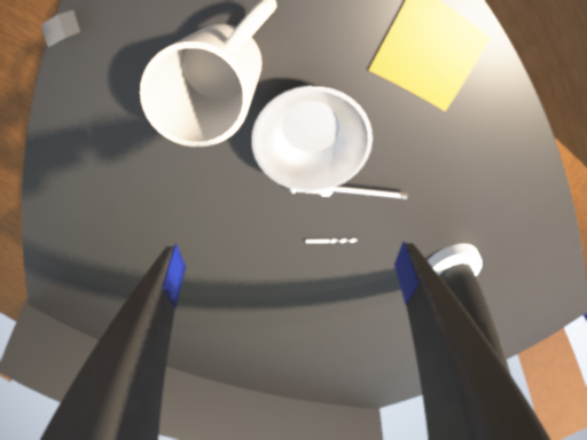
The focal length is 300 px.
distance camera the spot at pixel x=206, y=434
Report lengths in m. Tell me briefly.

Somewhere near 0.654 m.

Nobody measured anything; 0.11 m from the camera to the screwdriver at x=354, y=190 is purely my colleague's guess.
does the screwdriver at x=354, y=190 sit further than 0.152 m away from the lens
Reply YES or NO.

YES

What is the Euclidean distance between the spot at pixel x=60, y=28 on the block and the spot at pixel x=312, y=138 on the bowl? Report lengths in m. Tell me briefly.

About 0.246 m, straight-line.

